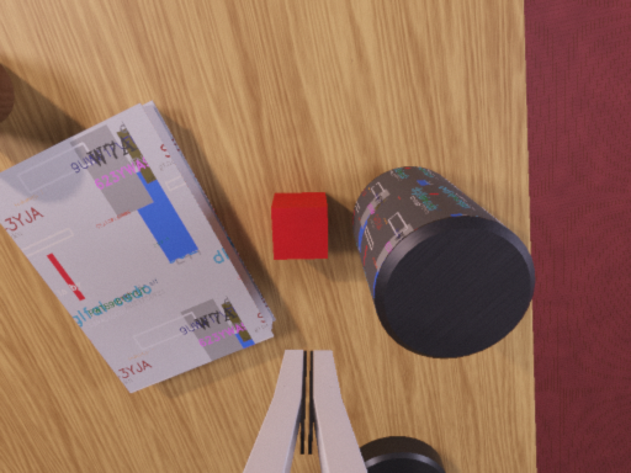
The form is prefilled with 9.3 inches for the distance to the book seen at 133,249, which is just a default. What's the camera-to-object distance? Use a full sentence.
Along the camera's viewing axis, the book seen at 133,249 is 11 inches out.
